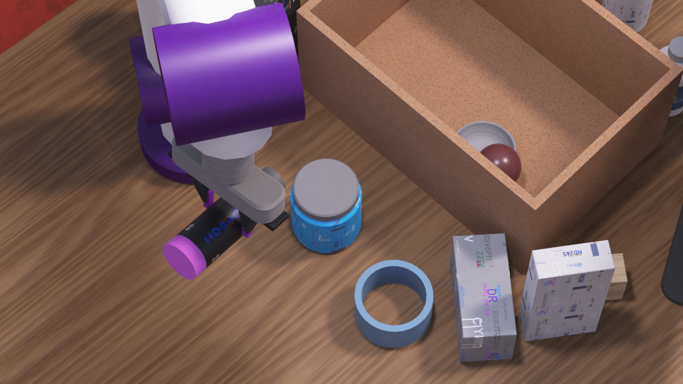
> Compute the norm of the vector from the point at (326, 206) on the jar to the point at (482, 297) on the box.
0.21 metres.
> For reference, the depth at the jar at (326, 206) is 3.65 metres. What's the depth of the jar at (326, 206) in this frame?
3.65 metres.
